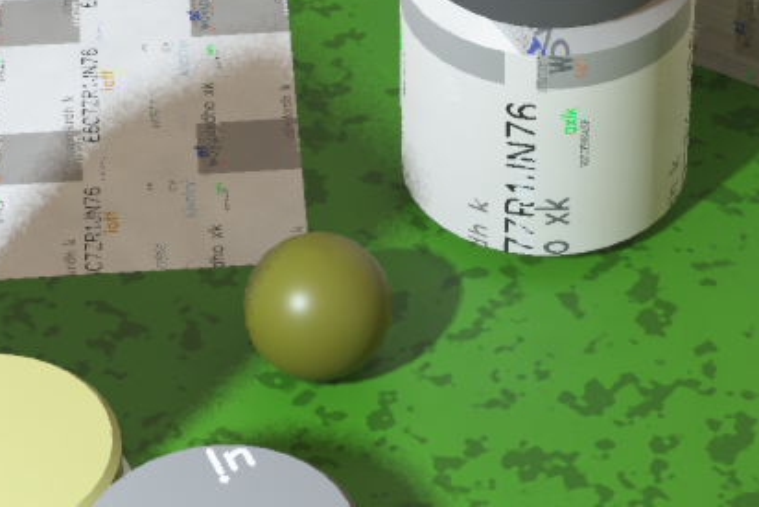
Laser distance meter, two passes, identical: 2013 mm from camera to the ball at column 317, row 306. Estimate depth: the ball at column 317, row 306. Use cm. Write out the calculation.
Distance from the camera ≈ 201.3 cm, as given
No estimate is needed, so the answer is 201.3 cm.
